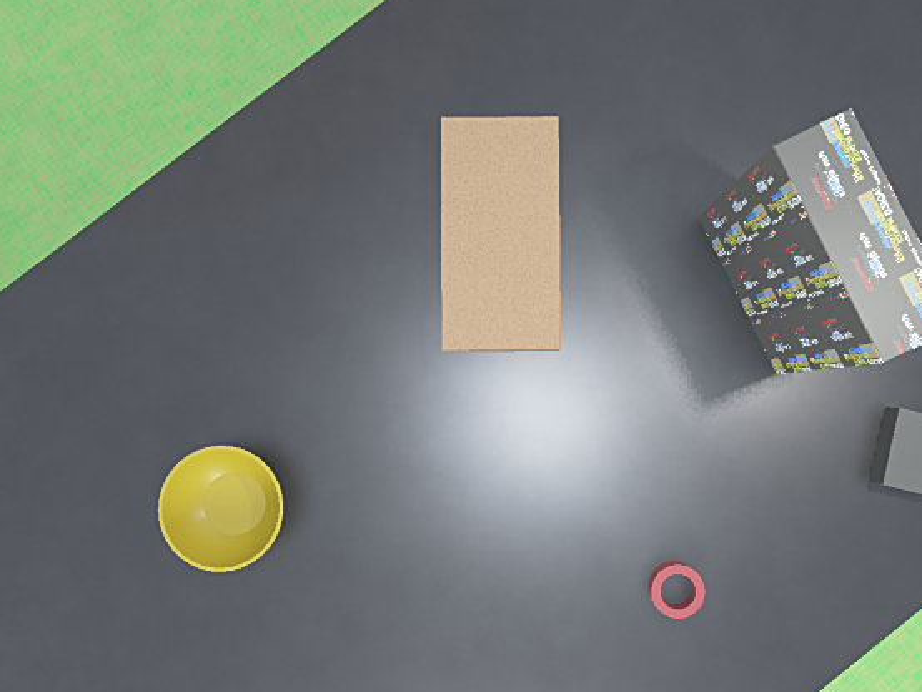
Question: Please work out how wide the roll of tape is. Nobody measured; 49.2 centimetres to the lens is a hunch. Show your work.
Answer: Depth ≈ 71.3 cm
Opposite edges: (655, 568), (696, 610)
Span in the image = sqrt((696 - 655)^2 + (610 - 568)^2) = 59 px
Focal length ≈ 790 px
Actual span = depth * span in the image / focal length = 71.3 * 59 / 790 = 5.3 cm
